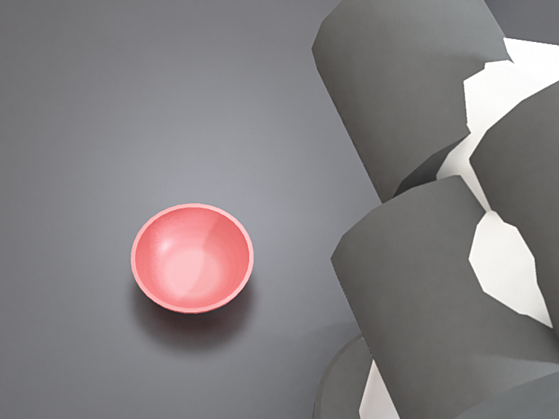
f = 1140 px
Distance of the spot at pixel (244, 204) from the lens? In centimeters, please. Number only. 88.2
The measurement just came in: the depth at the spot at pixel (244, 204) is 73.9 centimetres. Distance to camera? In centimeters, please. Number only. 73.9
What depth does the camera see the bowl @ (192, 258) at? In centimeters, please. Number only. 71.4
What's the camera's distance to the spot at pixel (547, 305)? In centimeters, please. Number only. 47.4
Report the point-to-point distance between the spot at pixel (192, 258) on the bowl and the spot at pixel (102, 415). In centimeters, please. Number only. 11.3
